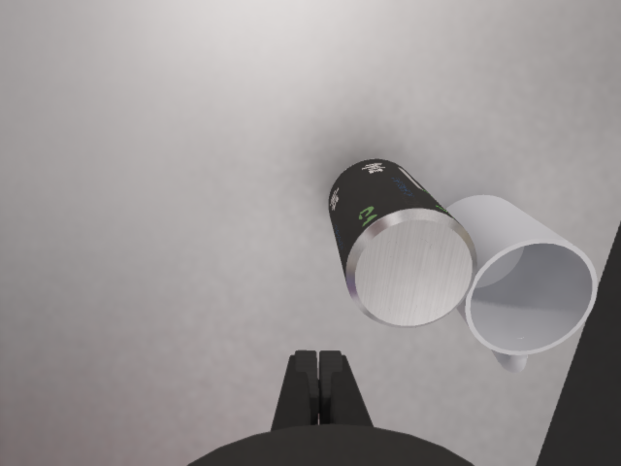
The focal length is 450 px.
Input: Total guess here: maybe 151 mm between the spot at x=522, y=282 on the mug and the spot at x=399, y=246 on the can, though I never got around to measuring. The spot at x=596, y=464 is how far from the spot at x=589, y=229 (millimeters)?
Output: 1418
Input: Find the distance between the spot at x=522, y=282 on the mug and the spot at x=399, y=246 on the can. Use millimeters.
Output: 172
